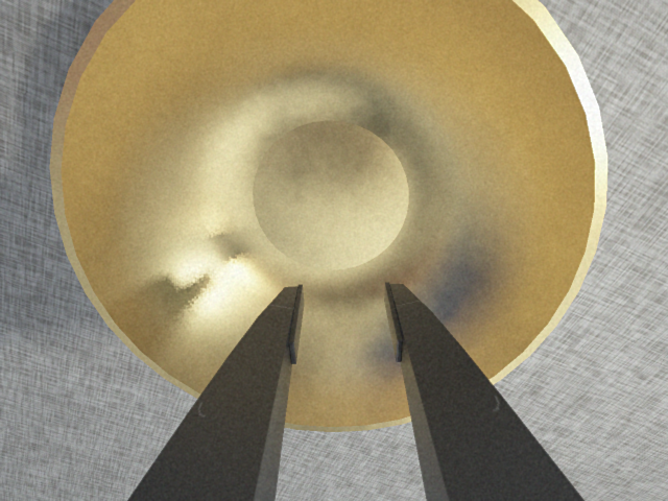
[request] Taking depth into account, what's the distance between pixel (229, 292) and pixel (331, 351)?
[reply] Roughly 51 millimetres.
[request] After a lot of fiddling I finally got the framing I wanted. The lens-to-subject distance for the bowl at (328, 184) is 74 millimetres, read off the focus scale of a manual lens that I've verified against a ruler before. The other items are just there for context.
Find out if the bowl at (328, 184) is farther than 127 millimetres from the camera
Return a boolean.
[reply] False
